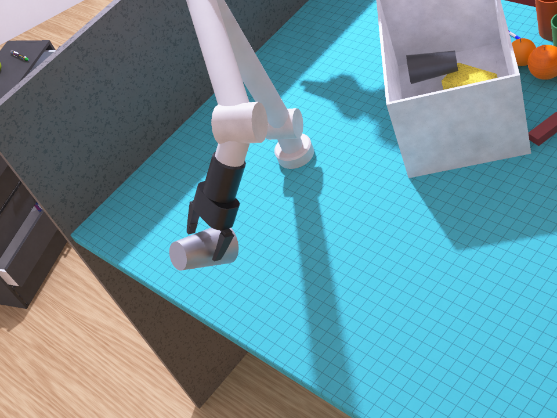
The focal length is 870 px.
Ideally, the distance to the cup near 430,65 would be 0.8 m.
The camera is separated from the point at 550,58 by 1.9 m.
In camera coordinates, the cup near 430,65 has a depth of 2 m.
